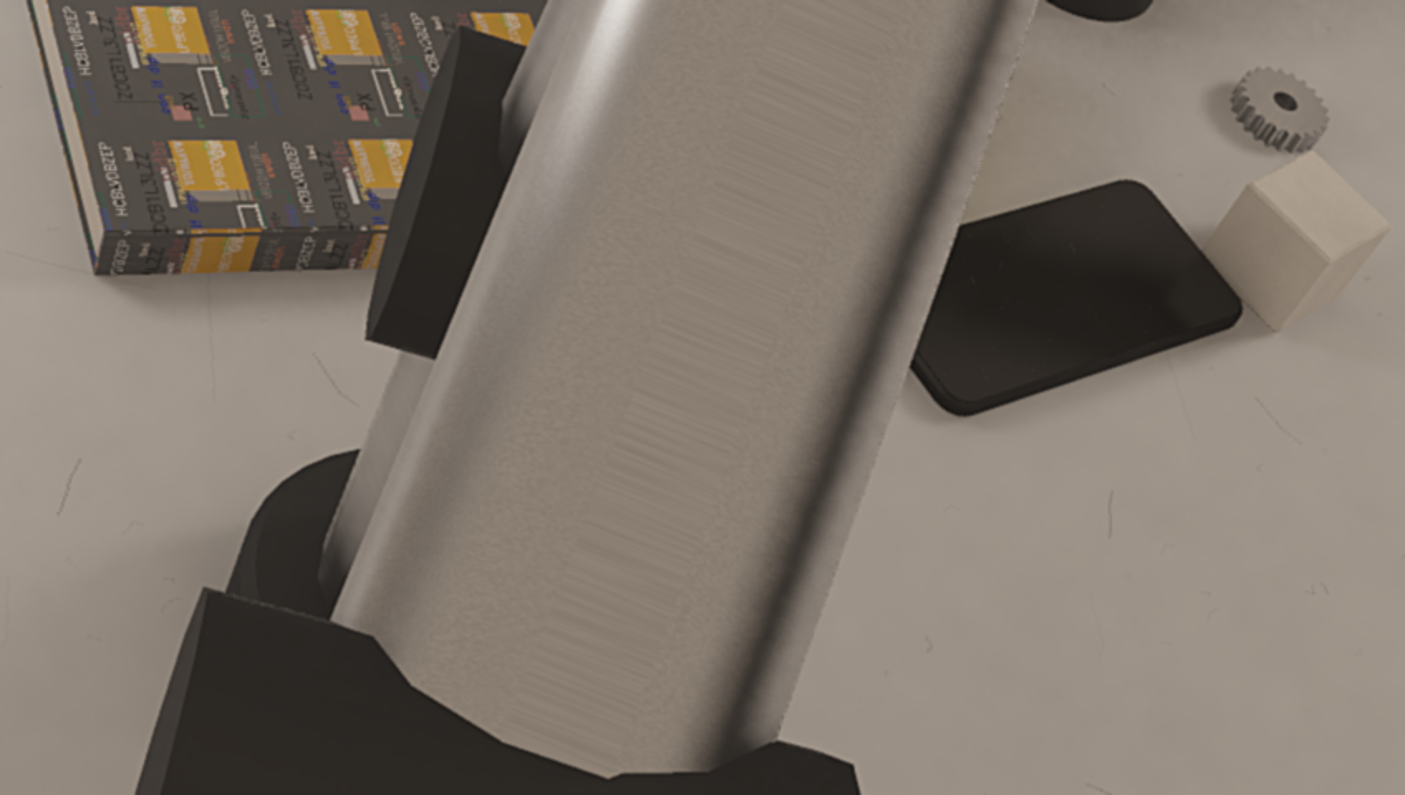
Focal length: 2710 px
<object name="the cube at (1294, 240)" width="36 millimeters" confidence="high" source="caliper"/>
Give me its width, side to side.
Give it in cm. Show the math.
True size = 3.6 cm, as given
Answer: 3.6 cm
